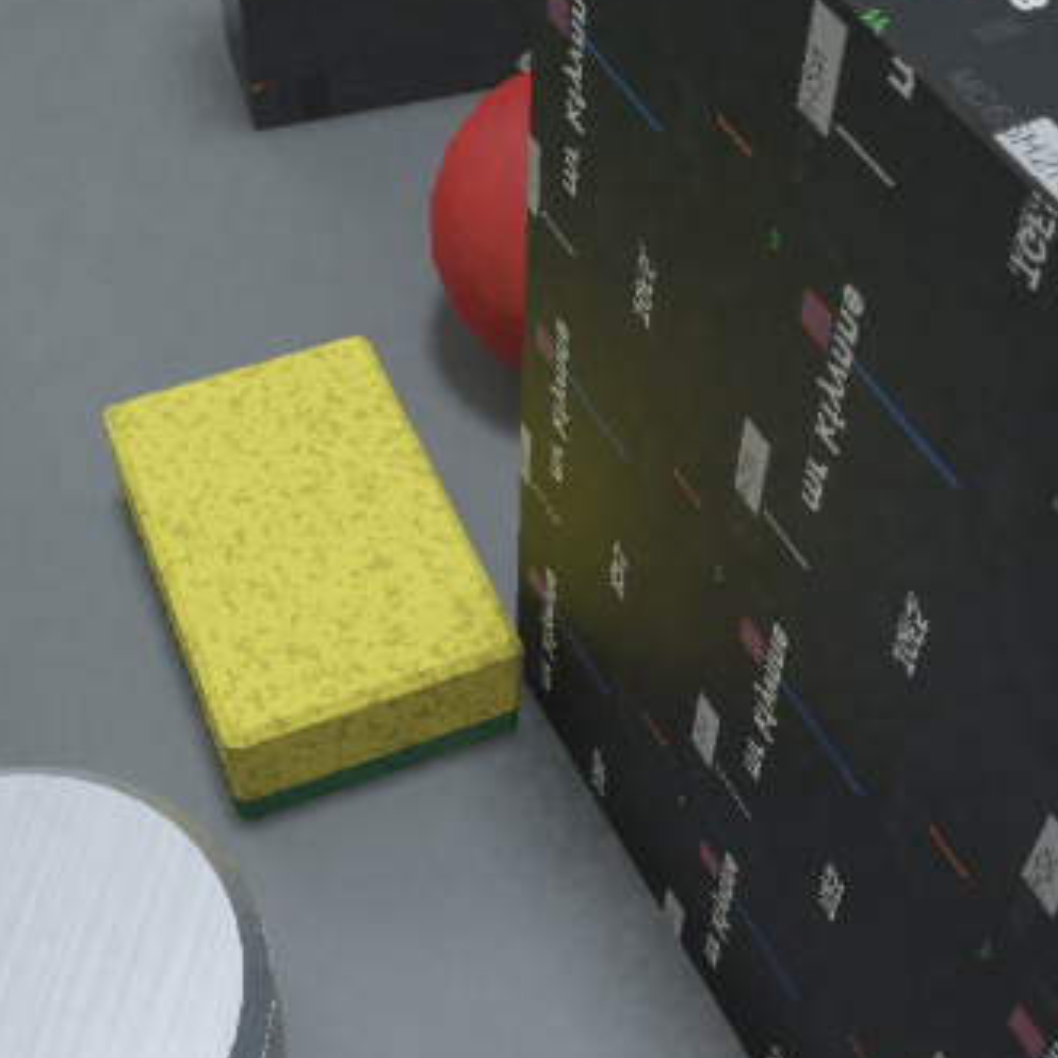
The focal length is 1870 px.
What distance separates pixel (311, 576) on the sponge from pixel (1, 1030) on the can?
3.9 inches
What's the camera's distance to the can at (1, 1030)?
11 inches
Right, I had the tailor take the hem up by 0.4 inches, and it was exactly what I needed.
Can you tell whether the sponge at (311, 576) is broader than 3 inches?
no
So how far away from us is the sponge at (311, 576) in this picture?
13.5 inches
